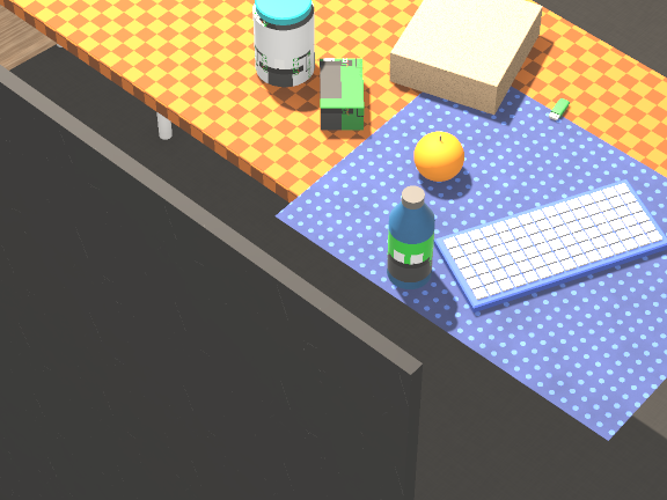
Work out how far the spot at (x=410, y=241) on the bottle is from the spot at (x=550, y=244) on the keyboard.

About 0.22 meters, straight-line.

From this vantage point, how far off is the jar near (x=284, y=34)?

Close to 2.59 meters.

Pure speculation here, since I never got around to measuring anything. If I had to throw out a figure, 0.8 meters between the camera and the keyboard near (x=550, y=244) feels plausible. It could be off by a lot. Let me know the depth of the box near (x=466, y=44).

About 2.65 meters from the camera.

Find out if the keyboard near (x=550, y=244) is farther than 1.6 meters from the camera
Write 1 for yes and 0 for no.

1

